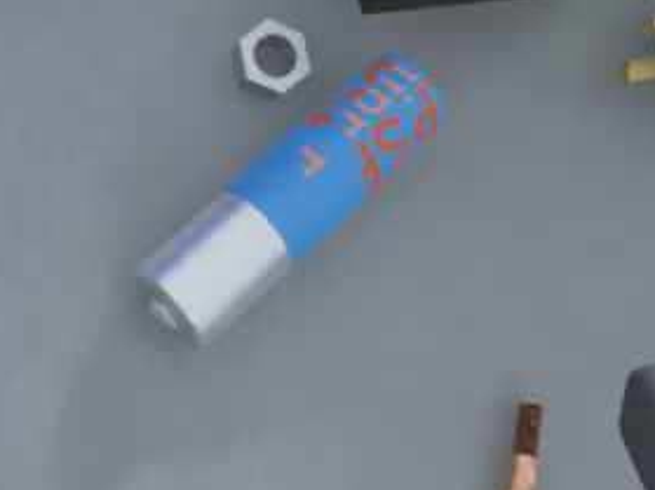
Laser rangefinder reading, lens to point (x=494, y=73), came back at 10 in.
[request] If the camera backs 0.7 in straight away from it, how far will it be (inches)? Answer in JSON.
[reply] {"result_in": 10.7}
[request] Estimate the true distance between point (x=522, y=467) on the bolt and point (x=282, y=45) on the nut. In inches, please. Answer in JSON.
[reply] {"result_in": 3.6}
